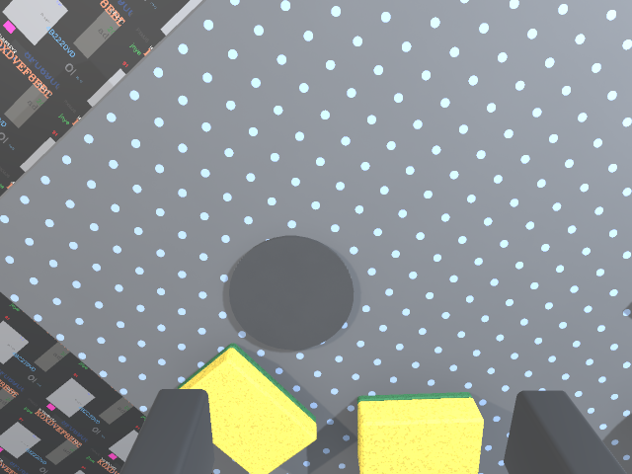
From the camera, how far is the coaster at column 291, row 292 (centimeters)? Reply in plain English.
Close to 34 centimetres.
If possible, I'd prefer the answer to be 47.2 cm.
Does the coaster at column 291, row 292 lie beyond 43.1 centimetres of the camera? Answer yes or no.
No
